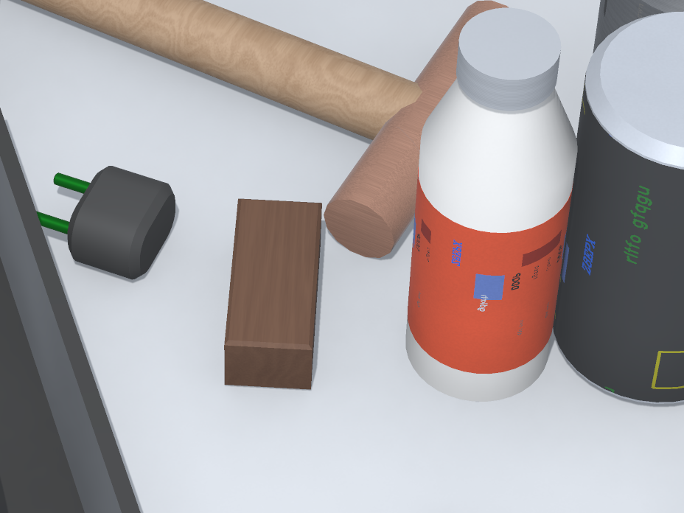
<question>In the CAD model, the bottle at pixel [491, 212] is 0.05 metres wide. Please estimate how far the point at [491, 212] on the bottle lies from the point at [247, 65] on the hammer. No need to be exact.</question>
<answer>0.18 metres</answer>
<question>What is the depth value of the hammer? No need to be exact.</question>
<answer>The depth is 1.01 metres.</answer>
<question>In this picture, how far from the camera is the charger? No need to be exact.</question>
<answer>It's 0.95 metres away.</answer>
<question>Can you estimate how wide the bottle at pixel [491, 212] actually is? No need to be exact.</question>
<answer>0.05 metres wide.</answer>
